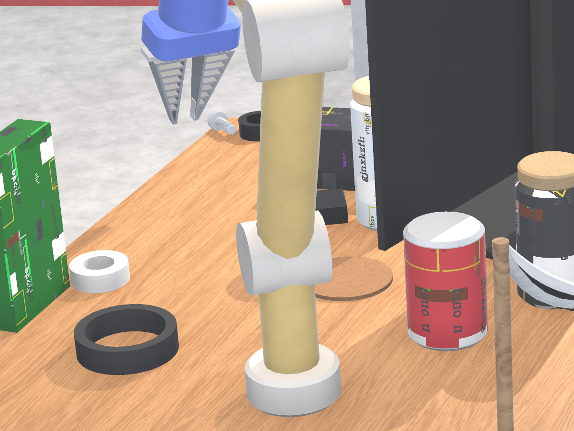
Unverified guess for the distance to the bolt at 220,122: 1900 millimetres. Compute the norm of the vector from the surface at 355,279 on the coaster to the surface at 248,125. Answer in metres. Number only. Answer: 0.4
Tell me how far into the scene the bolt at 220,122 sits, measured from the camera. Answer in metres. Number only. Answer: 2.4
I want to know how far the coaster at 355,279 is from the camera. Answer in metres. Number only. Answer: 2.02
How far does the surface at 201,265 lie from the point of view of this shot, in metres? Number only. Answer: 2.08
